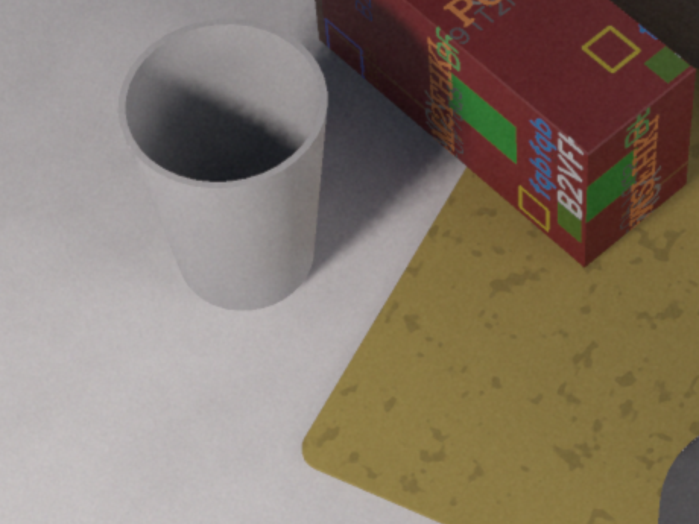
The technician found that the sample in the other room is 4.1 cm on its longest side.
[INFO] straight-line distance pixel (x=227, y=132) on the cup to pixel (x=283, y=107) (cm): 3.6
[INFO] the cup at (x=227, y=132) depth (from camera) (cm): 125.4
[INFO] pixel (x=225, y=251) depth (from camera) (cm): 120.9
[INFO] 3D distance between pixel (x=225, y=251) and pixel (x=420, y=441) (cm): 11.5
